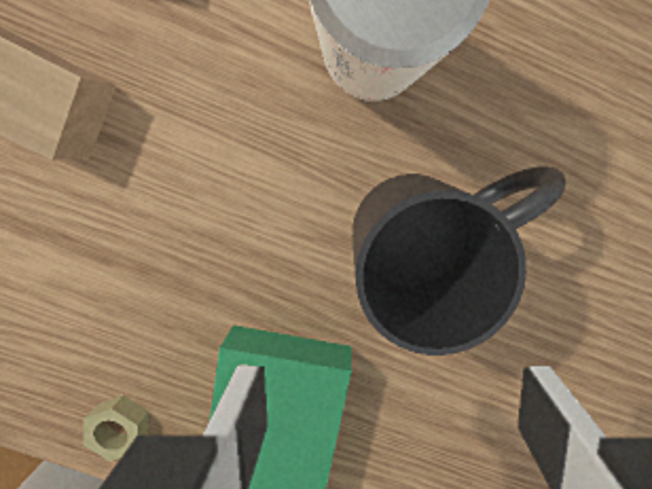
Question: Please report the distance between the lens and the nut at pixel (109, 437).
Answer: approximately 31 cm

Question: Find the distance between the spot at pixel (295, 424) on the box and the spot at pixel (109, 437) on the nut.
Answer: approximately 12.7 cm

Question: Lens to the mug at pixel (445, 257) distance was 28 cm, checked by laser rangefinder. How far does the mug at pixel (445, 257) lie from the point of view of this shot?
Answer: 28 cm

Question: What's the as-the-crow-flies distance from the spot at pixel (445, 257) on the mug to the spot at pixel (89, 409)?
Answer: approximately 24.1 cm

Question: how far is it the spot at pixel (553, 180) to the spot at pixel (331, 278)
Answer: approximately 13.5 cm

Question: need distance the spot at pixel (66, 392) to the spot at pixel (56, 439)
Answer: approximately 3.5 cm

